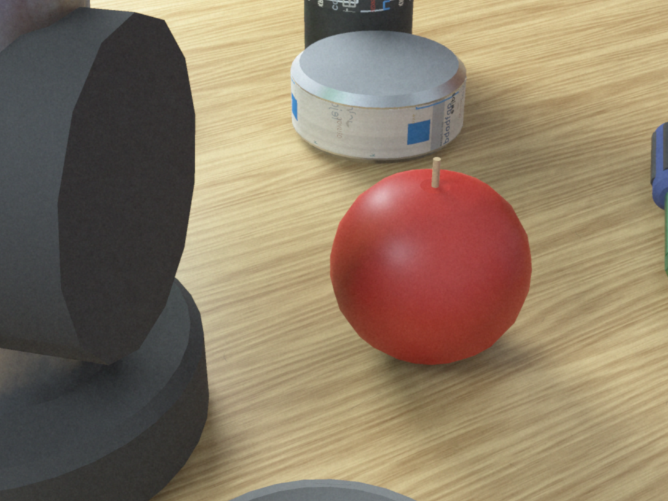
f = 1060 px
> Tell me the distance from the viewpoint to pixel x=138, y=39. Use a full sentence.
The distance between the lens and pixel x=138, y=39 is 27.8 centimetres.
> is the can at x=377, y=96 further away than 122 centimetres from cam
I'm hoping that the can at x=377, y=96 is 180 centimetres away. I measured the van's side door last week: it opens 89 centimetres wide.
Nope
